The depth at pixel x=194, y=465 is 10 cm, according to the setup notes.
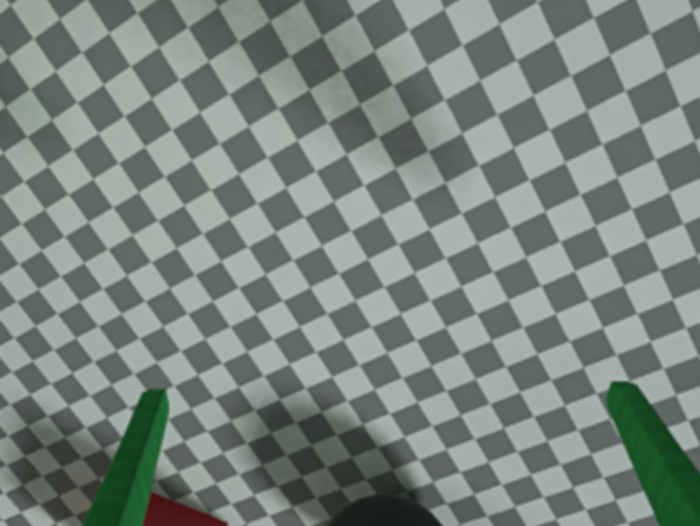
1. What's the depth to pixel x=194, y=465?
10 cm
